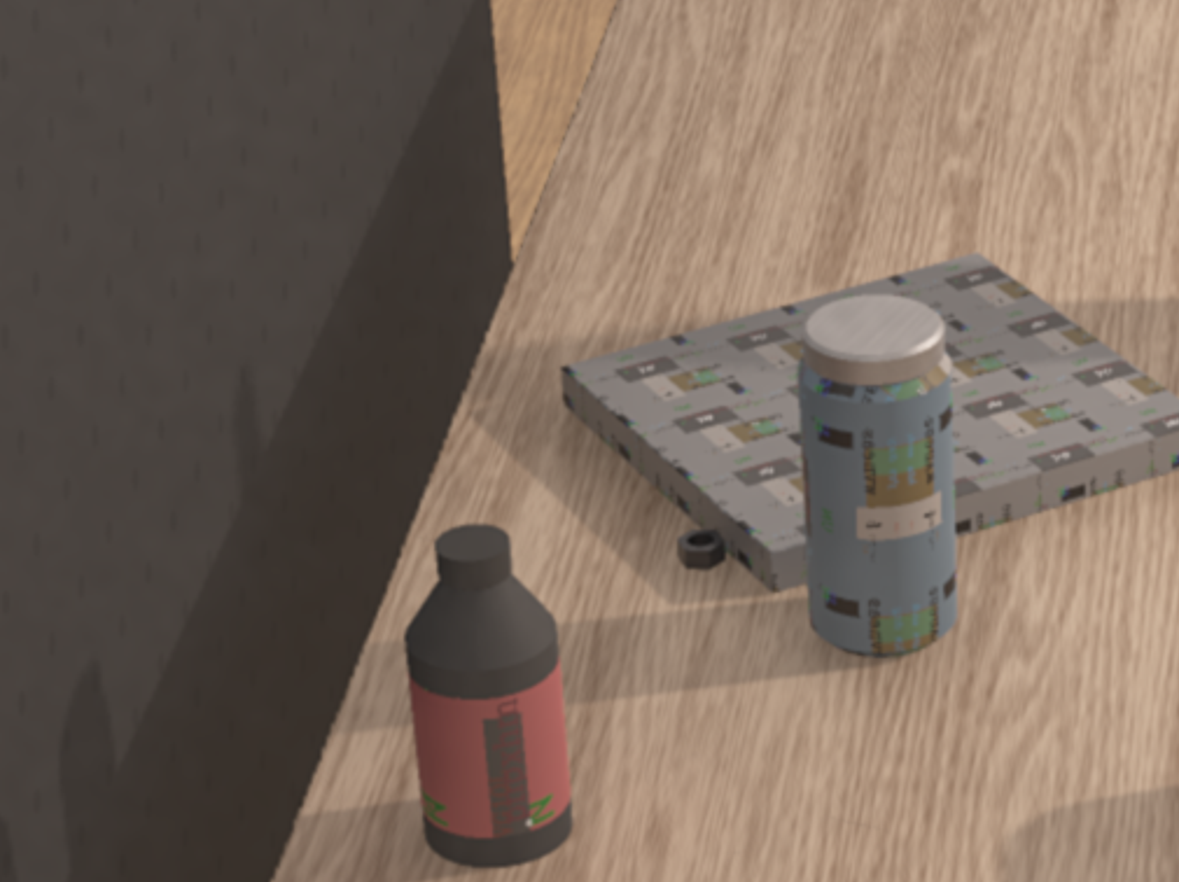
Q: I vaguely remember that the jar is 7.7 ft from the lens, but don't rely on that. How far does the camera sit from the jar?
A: The jar sits about 6.1 ft away.
